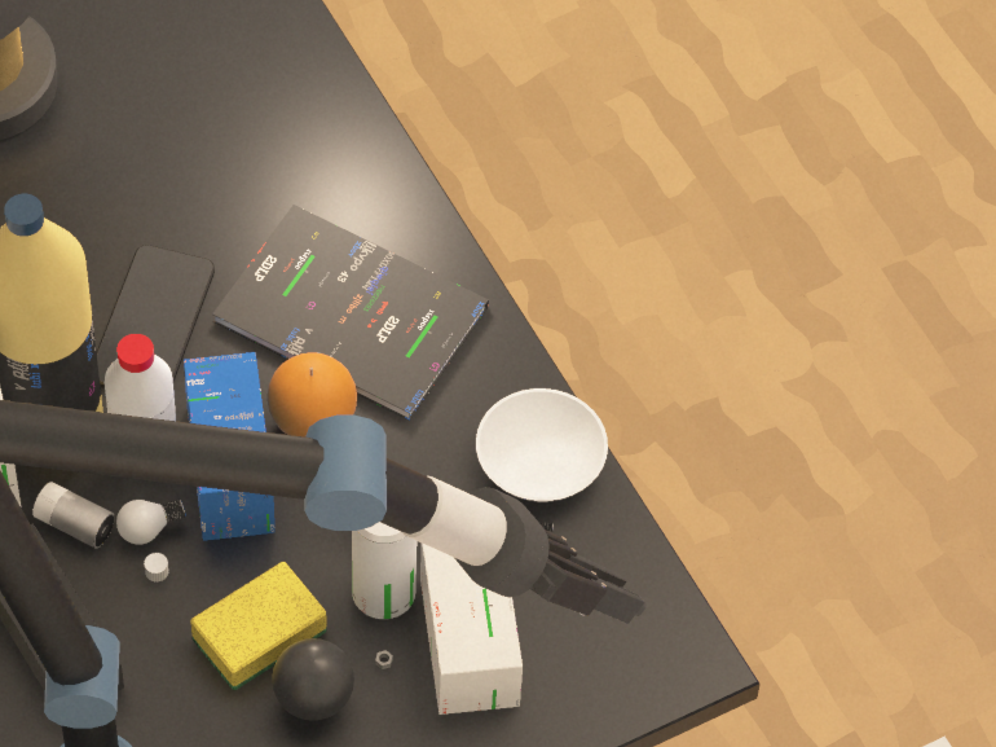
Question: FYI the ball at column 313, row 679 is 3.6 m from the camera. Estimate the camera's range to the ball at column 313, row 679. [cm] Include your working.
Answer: Depth = 360.0 cm (given)
Answer: 360.0 cm
